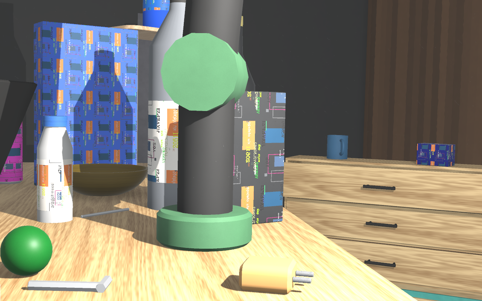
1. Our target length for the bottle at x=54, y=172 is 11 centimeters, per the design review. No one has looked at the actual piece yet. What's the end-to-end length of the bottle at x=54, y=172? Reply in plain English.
That's around 13.3 centimeters.
